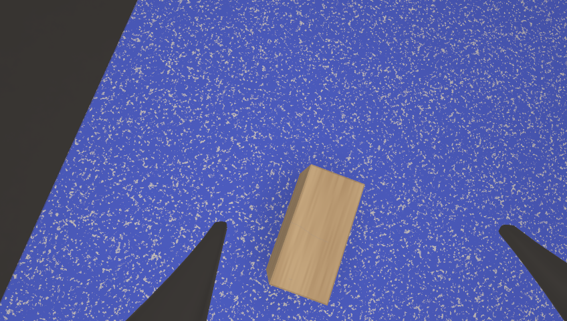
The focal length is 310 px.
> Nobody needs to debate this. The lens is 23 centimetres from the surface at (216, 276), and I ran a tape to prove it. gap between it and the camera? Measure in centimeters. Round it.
23 centimetres
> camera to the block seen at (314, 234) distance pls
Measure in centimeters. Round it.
~19 centimetres
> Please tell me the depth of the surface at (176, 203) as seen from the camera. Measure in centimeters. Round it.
~24 centimetres
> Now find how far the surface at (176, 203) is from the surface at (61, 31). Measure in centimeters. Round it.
~114 centimetres
